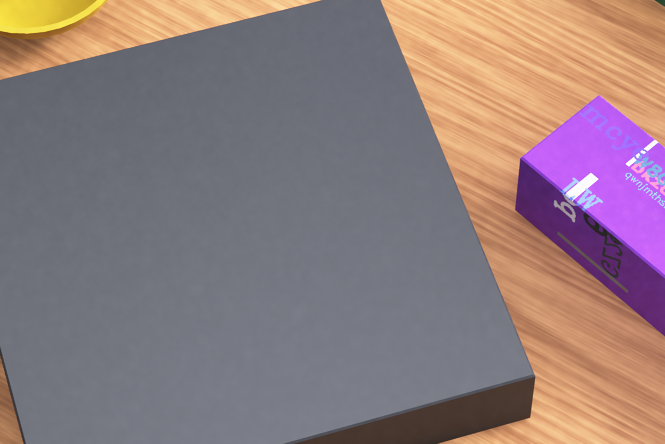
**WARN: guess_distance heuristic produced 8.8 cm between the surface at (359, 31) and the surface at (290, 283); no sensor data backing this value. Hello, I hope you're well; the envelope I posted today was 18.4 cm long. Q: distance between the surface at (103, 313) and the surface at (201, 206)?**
About 6.1 cm.

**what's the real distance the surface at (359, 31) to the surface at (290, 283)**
About 12.6 cm.

